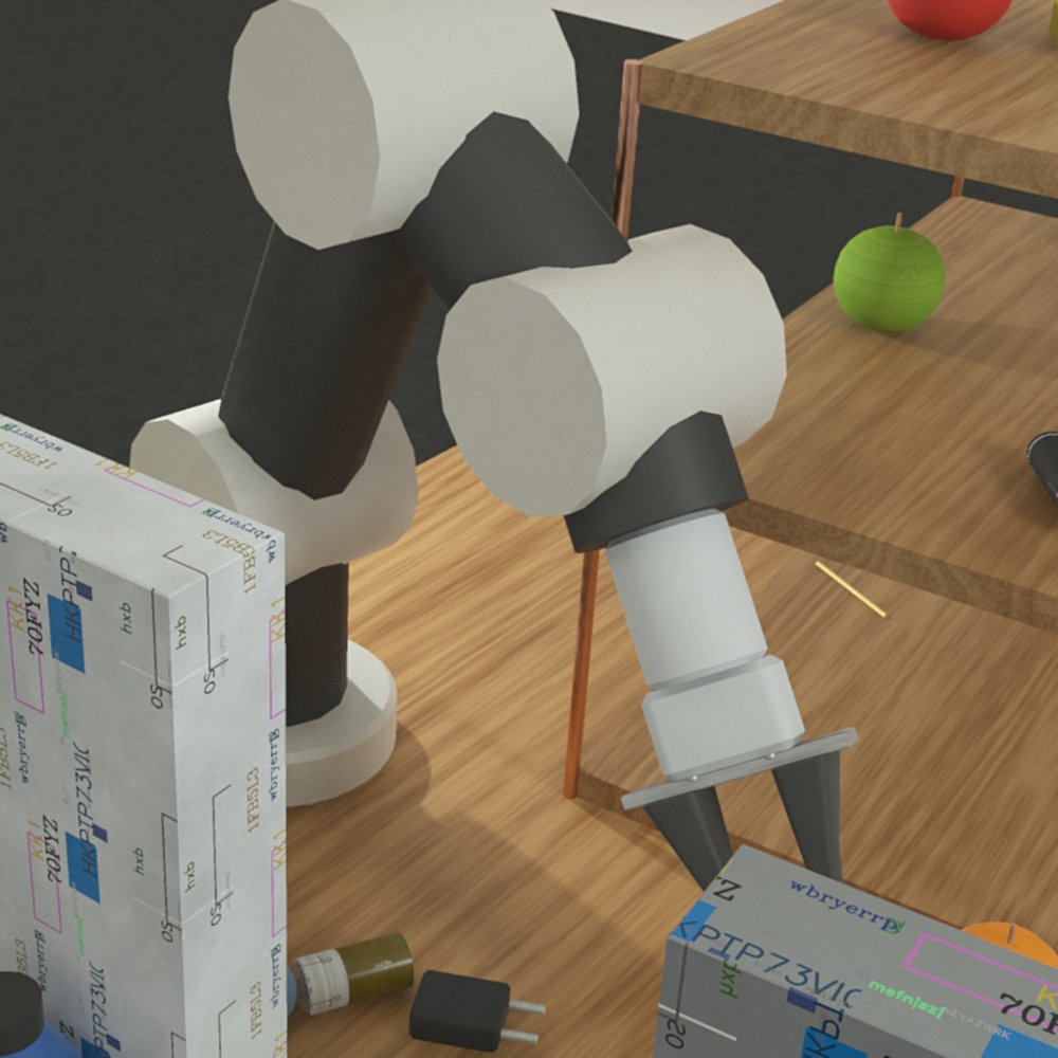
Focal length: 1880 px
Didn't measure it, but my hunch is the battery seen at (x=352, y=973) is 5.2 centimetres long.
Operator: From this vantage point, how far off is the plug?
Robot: It's 83.3 centimetres away.
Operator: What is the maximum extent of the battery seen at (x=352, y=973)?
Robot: I make the battery seen at (x=352, y=973) about 5.3 centimetres.
